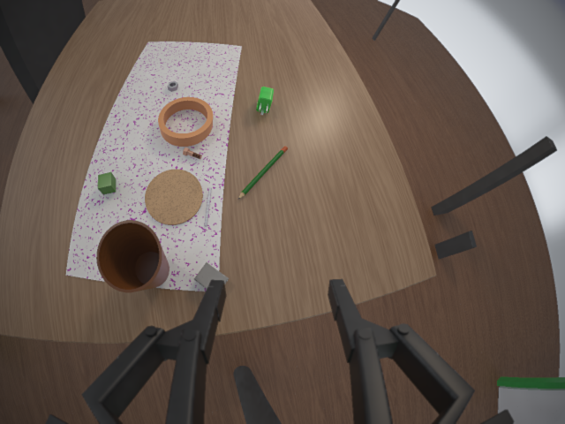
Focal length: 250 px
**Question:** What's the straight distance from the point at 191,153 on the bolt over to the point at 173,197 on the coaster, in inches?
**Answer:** 3.1 in

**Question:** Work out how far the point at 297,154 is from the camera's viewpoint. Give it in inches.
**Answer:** 17.1 in

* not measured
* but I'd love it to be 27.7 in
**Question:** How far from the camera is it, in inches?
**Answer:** 17.1 in

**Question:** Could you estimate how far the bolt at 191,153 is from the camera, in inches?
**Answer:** 14.6 in

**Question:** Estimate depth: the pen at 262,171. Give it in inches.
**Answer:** 15.5 in

